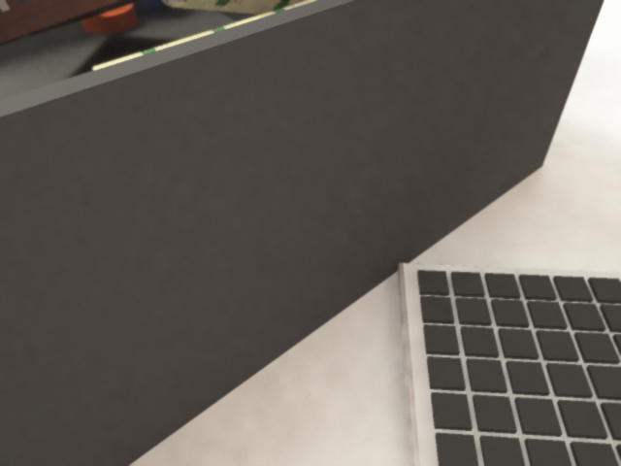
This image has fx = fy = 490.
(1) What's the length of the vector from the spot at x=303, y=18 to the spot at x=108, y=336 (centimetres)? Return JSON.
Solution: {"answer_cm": 12.5}
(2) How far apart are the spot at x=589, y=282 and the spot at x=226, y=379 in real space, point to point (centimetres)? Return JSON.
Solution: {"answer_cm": 20.5}
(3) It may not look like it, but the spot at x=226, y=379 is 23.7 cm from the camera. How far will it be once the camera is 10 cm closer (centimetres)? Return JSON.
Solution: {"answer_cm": 13.7}
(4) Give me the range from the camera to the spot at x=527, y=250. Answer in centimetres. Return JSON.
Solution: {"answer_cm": 31.3}
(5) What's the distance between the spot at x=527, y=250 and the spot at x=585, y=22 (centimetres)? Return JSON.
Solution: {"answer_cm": 14.1}
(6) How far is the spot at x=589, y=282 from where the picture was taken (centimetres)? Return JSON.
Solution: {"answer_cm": 27.4}
